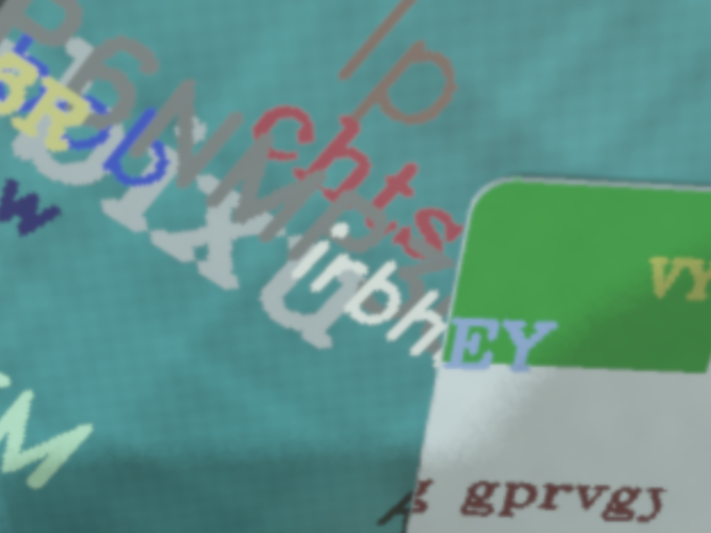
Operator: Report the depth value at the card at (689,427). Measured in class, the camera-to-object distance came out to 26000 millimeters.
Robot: That 26000 millimeters doesn't fit this picture. I'd estimate 120 millimeters.
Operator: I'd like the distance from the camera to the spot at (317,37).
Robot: 96 millimeters.
